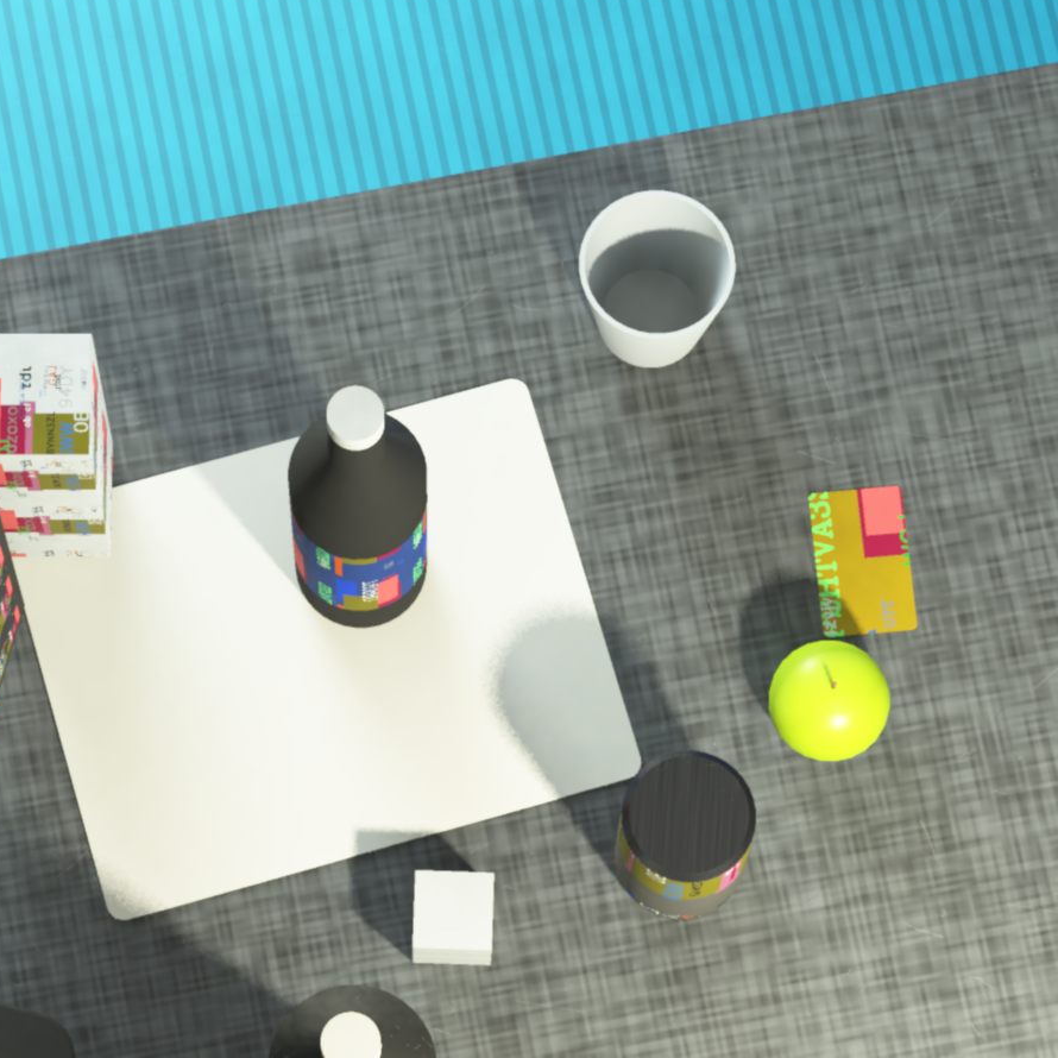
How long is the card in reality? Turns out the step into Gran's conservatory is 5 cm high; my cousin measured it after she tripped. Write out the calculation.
Depth ≈ 309.0 cm
Edges: (854, 489), (870, 632)
Size in the image = √((870 - 854)² + (632 - 489)²) = 144 px
Focal length ≈ 5360 px
Actual size = depth · size in the image / focal length = 309.0 · 144 / 5360 = 8.3 cm
